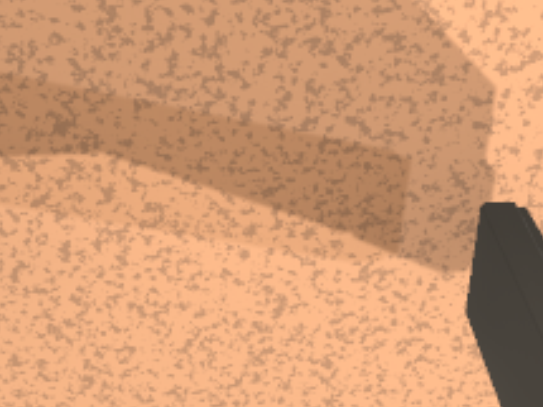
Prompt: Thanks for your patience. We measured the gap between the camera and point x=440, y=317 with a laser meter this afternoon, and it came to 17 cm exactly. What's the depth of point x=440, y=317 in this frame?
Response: 17 cm

